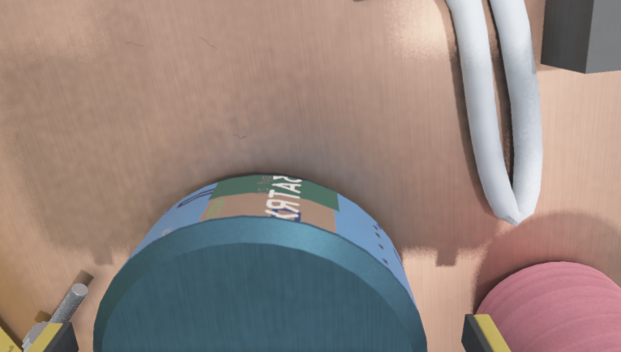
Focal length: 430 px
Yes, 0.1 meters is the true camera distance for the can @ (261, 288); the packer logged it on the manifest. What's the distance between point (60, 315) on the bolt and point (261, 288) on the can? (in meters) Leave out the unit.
0.081
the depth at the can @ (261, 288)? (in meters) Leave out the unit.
0.1
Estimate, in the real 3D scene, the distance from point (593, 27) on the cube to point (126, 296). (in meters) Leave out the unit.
0.121
